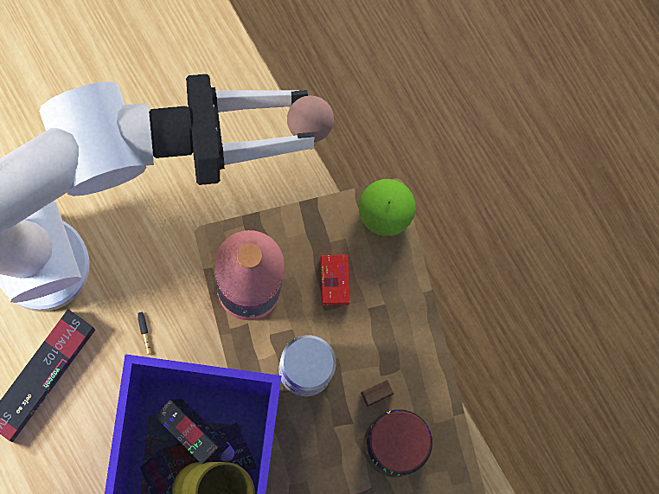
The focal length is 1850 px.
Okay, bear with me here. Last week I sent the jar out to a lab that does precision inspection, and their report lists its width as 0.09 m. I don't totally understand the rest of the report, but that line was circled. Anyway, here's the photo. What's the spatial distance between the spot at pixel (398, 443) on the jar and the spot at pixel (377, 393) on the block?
Approx. 0.1 m.
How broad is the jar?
0.09 m.
